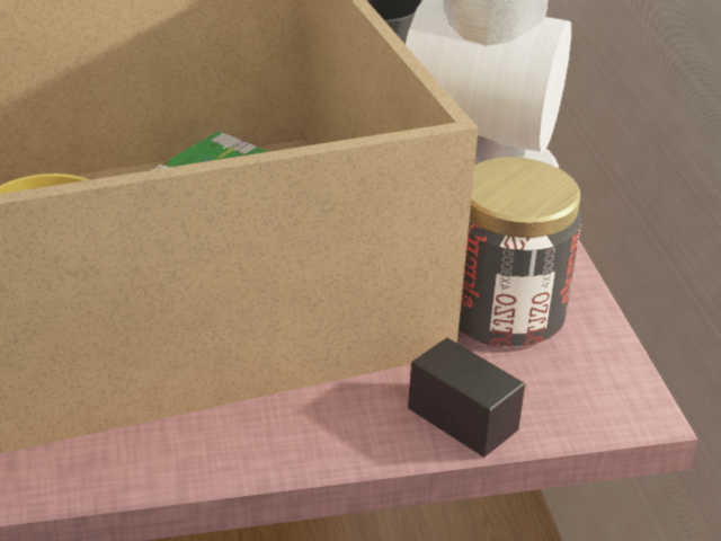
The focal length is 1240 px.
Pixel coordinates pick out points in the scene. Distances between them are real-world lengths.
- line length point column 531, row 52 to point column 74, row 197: 354mm
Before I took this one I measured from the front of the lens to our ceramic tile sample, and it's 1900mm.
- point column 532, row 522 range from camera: 1955mm
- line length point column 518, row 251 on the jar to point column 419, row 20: 205mm
